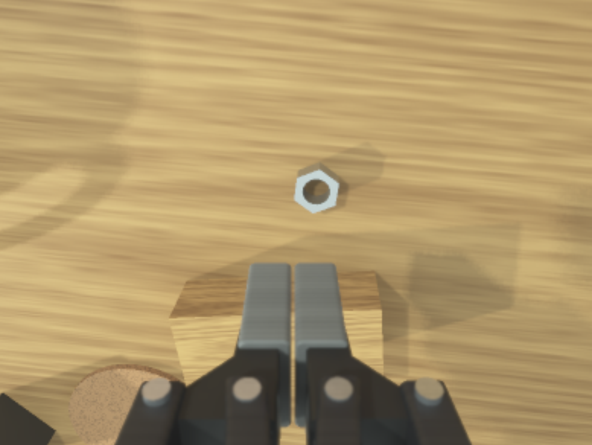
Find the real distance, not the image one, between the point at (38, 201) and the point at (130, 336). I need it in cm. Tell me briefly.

Looks like 9 centimeters.

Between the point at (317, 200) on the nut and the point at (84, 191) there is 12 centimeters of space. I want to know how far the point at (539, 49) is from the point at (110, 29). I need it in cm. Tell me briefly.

Straight line: 19 centimeters.

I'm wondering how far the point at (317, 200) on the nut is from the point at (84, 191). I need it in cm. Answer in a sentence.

It comes to 12 centimeters.

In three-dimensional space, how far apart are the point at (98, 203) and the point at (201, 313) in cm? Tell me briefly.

Straight line: 8 centimeters.

